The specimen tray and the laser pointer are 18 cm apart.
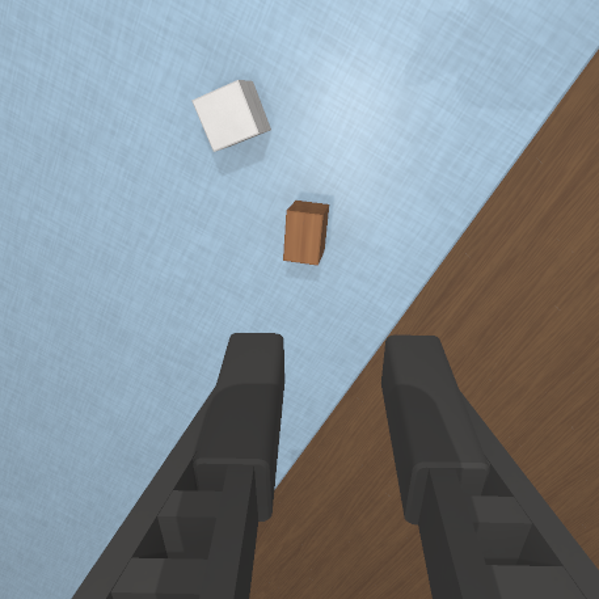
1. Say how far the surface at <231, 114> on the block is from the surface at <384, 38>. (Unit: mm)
108 mm
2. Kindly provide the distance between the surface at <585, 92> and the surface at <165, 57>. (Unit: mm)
992 mm
